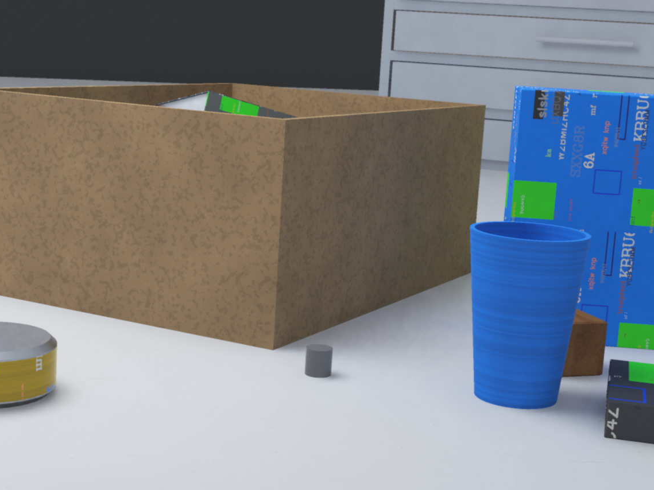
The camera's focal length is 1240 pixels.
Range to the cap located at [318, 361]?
Around 84.5 centimetres.
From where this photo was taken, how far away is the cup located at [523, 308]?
Around 78.7 centimetres.
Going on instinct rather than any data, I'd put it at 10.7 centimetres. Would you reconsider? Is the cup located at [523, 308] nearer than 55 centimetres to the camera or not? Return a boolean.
False
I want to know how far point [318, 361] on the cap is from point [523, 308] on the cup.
Around 14.8 centimetres.
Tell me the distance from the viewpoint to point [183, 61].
Around 461.3 centimetres.
